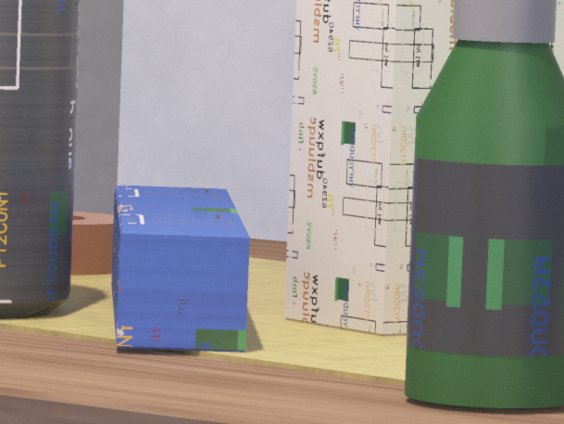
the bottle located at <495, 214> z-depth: 1.22 meters
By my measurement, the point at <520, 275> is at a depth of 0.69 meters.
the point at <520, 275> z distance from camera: 0.69 meters
